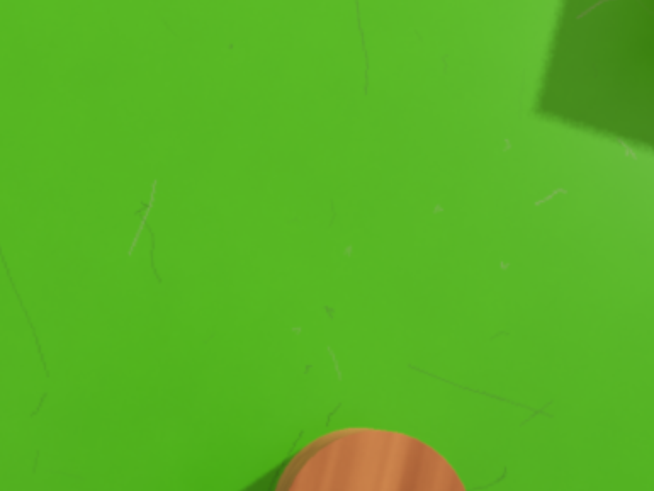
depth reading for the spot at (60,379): 18.8 cm
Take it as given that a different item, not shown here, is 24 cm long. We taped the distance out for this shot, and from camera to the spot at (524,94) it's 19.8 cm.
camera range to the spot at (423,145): 19.4 cm
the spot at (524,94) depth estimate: 19.8 cm
